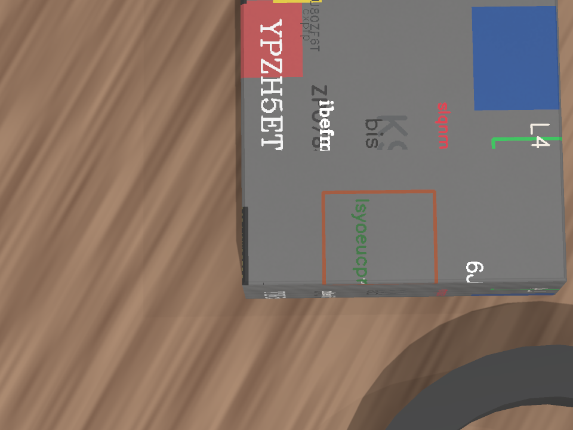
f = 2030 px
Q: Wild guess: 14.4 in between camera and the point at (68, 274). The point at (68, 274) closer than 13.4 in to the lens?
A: Nope.
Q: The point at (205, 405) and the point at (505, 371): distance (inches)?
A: 3 in.
